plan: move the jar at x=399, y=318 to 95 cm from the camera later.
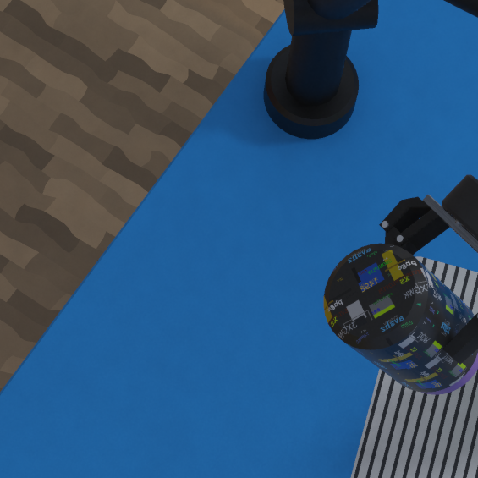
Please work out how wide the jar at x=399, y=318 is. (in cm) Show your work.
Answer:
Distance from the camera ≈ 136.6 cm
Edges: (372, 363), (437, 277)
Apparent size = √((437 - 372)² + (363 - 277)²) = 108 px
Focal length ≈ 2210 px
Physical size = distance from the camera × apparent size / focal length = 136.6 × 108 / 2210 = 6.7 cm
